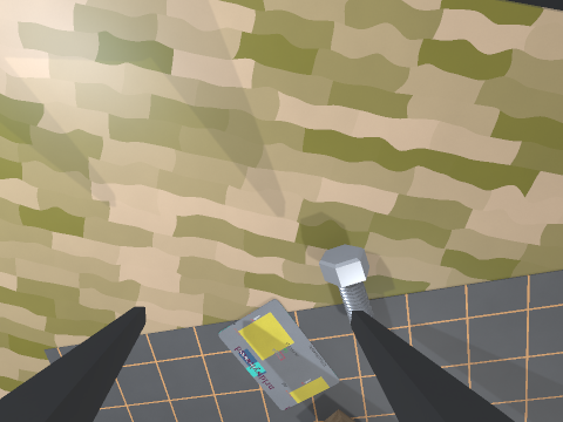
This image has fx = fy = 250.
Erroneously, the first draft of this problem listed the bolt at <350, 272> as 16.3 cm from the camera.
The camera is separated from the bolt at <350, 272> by 15.5 cm.
